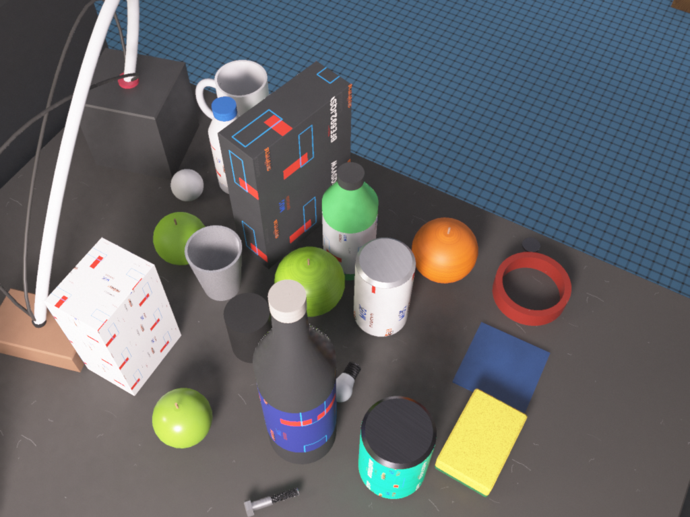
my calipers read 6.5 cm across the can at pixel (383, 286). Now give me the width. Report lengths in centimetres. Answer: 6.5 cm
